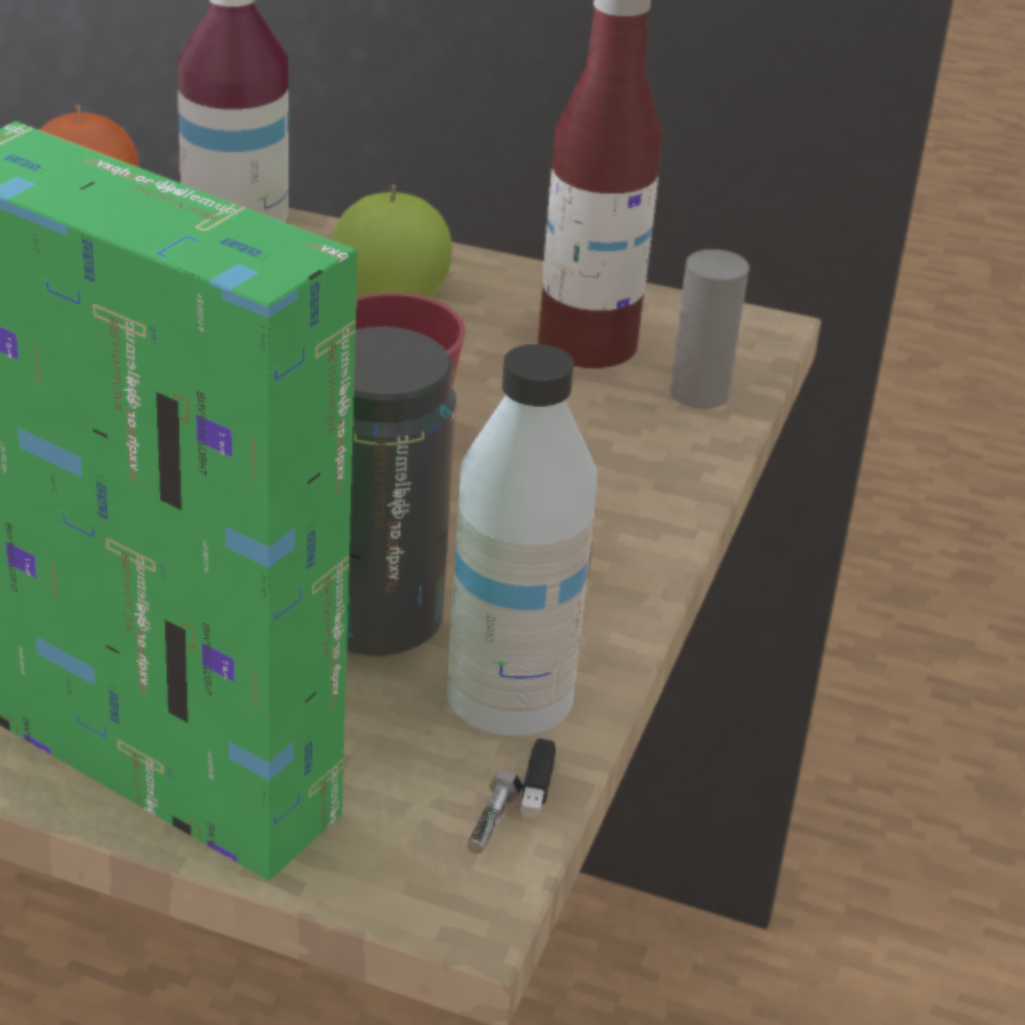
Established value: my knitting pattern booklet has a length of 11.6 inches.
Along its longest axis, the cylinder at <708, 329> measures 3.6 inches.
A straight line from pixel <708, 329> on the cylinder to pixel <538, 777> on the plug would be 13.7 inches long.
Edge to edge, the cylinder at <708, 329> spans 1.3 inches.
